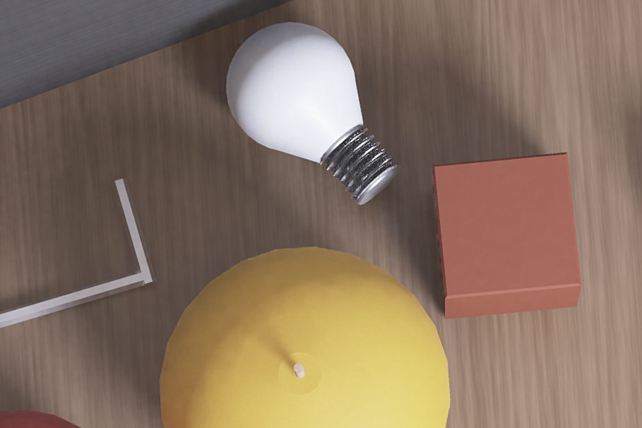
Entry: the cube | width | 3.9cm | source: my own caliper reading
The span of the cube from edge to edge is 3.9cm.
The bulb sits 104cm from the camera.
